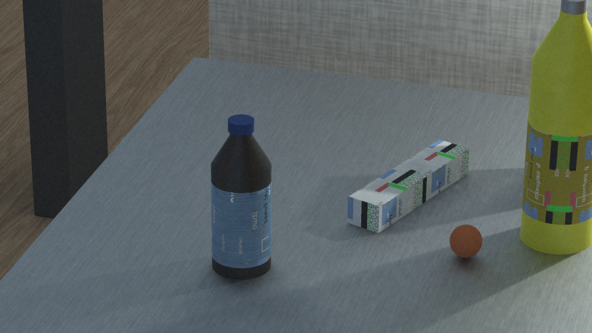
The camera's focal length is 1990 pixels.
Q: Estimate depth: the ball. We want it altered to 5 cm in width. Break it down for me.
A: Real span ≈ 3.8 cm
Edge pixels: (449, 241), (482, 241)
Apparent span = 482 - 449 = 33 px
Distance from the camera = focal length × real span / apparent span = 1990 × 3.8 / 33 = 229.2 cm
